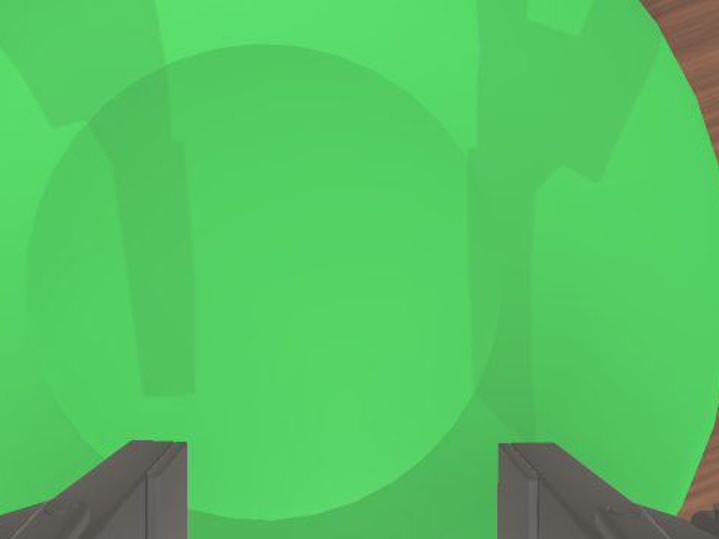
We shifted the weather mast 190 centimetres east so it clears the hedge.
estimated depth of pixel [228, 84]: 15 centimetres.
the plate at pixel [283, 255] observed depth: 15 centimetres.
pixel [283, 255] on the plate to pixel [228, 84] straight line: 4 centimetres.
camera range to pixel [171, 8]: 15 centimetres.
